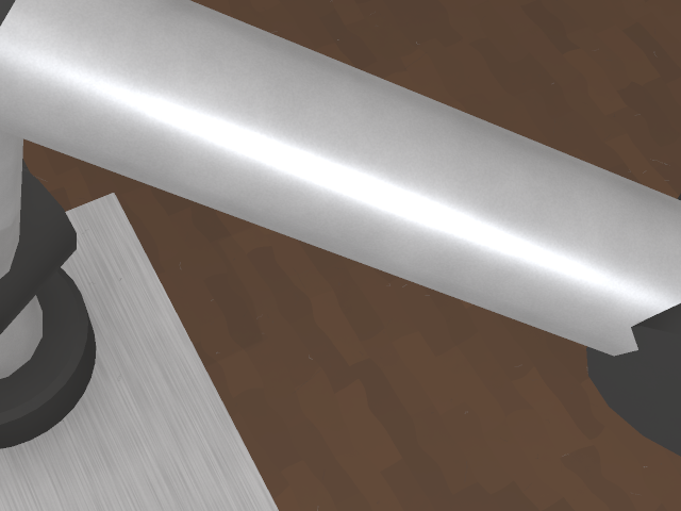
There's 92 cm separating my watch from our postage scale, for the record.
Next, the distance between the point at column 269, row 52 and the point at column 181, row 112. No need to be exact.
approximately 4 cm
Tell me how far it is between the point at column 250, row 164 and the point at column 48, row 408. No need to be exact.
approximately 29 cm
